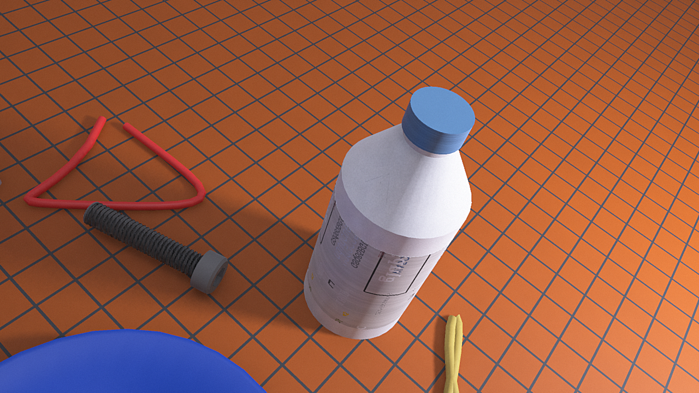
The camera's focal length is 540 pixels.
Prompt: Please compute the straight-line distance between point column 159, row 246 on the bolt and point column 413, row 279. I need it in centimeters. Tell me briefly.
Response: Around 15.6 cm, point to point.

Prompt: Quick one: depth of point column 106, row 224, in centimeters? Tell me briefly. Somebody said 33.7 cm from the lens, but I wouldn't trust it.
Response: Around 33.4 cm.

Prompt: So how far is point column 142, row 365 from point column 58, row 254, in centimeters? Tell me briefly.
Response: Just about 9.8 cm.

